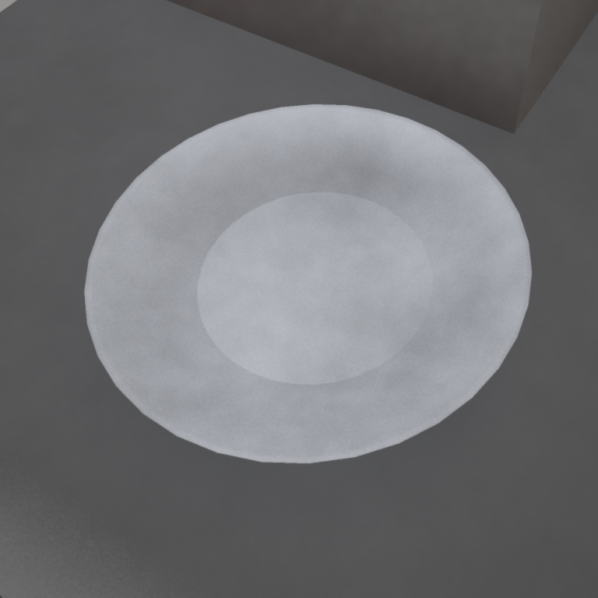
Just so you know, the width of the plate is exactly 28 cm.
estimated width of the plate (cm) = 28
